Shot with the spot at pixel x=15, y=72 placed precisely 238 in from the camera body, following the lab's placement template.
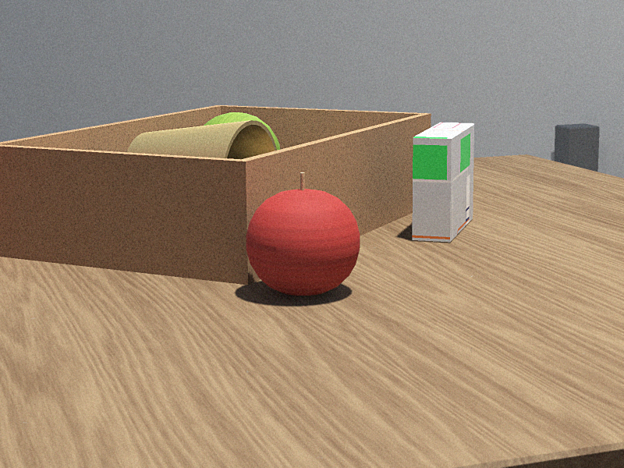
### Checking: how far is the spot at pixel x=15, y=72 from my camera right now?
That's 238 in.

